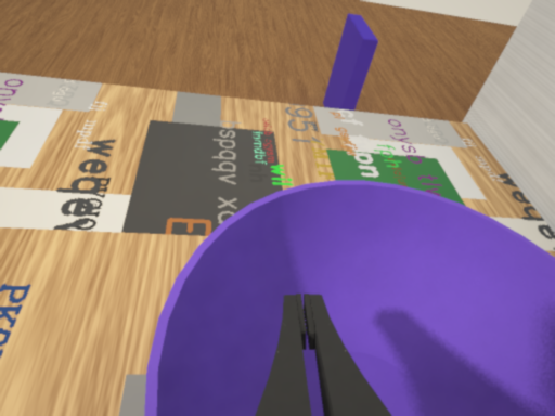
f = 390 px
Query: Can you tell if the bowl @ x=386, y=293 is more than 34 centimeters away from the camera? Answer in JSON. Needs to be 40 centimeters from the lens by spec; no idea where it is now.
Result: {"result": false}
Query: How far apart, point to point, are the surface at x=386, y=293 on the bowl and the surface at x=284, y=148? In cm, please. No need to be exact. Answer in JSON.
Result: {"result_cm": 16}
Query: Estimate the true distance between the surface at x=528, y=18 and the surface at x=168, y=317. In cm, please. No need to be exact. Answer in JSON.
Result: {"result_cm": 39}
